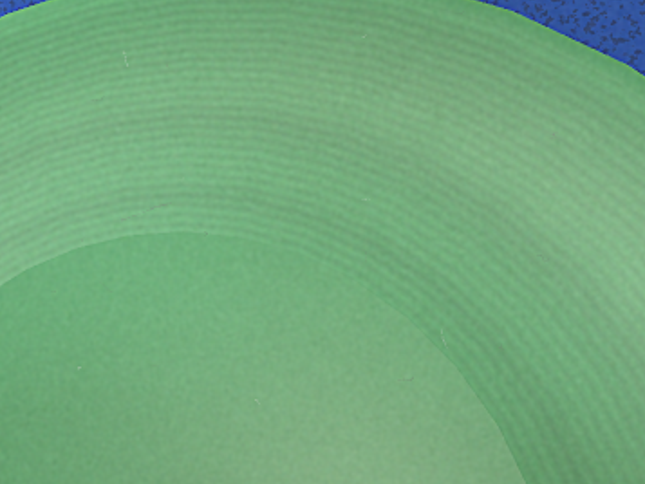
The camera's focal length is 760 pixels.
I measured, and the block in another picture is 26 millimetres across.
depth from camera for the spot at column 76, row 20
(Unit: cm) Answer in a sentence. The camera is 15.3 cm from the spot at column 76, row 20.
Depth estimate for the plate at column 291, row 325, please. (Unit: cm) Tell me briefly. 14.2 cm from the camera.
